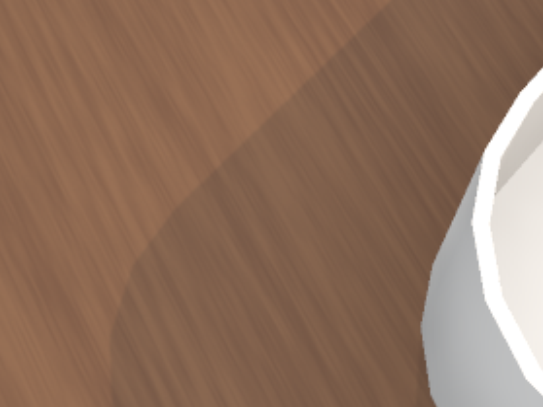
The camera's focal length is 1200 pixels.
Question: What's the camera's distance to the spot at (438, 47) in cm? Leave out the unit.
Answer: 27

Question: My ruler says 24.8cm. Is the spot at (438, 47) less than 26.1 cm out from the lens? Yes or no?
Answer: yes

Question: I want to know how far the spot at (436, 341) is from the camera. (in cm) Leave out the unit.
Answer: 20.6

